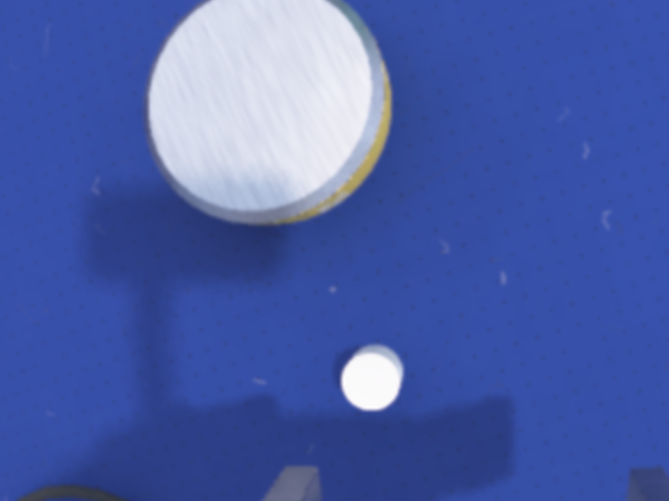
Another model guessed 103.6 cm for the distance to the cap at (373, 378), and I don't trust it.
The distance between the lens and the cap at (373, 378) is 23.2 cm.
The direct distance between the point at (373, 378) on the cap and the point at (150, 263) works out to 10.1 cm.
